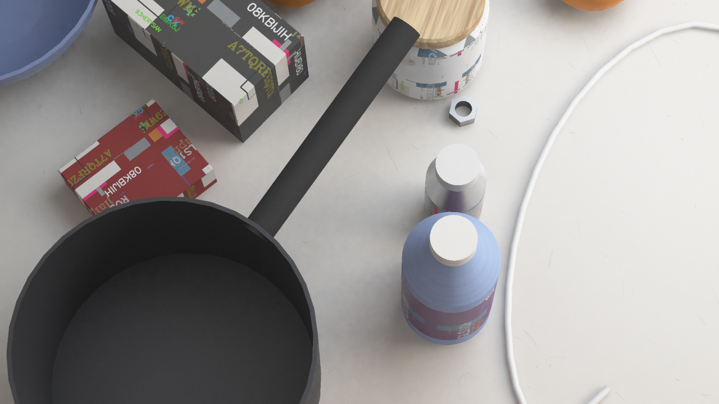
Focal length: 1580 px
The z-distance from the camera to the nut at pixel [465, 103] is 117.6 cm.
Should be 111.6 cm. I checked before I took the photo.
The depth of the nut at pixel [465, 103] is 111.6 cm.
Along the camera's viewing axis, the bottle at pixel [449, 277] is 95.5 cm out.
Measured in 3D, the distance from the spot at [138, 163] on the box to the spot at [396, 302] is 20.1 cm.
